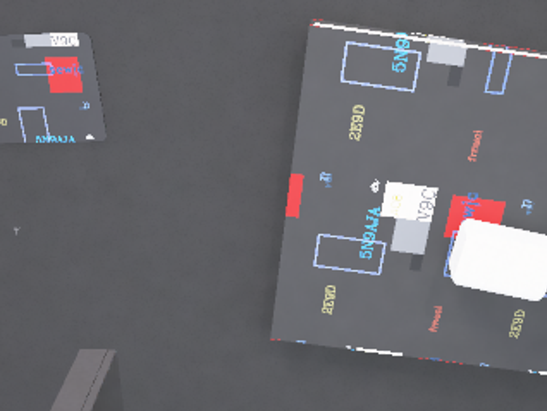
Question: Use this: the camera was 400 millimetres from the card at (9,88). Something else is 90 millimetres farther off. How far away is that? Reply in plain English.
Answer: That comes to 490 millimetres.

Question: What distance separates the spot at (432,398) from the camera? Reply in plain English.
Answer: The camera is separated from the spot at (432,398) by 462 millimetres.

